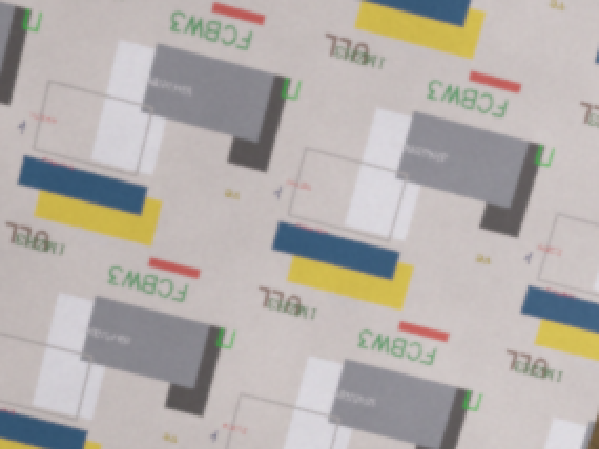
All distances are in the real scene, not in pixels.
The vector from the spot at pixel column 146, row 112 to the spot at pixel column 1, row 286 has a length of 6.5 centimeters.
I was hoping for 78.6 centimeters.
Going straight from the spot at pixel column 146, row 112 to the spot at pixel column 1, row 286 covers 6.5 centimeters.
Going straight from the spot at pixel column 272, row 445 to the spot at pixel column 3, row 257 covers 9.4 centimeters.
